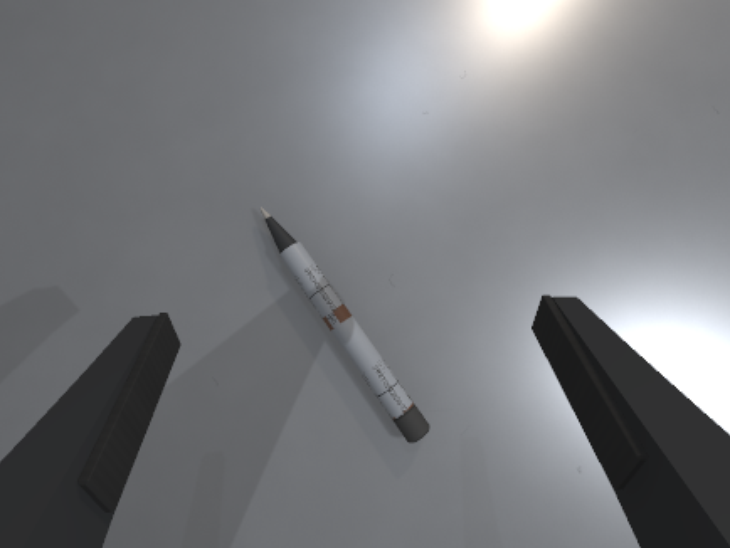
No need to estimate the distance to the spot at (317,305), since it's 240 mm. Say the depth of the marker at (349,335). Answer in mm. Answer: 236
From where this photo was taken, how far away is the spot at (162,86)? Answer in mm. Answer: 272
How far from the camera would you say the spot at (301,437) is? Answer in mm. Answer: 244
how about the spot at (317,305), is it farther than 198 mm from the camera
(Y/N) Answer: Y.
